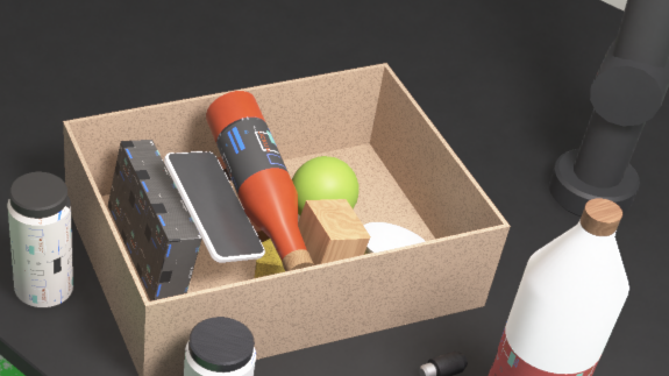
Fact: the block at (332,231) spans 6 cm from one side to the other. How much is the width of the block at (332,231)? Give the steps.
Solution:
True span ≈ 6.0 cm (given)
So the width is 6.0 cm.
